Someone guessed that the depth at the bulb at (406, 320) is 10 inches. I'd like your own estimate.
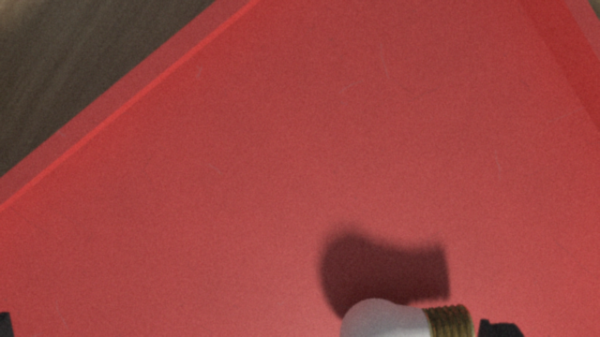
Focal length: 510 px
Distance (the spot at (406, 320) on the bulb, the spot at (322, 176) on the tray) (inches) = 2.4
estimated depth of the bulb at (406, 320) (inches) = 7.2
